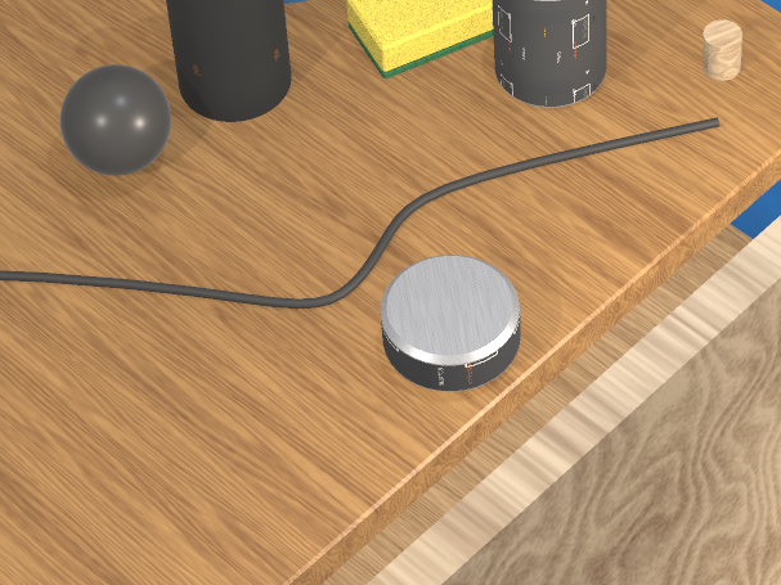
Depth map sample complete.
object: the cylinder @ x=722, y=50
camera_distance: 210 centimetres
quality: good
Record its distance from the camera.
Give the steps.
Distance from the camera = 210.0 cm, as given
There's nothing to calculate: the depth is 210.0 cm.
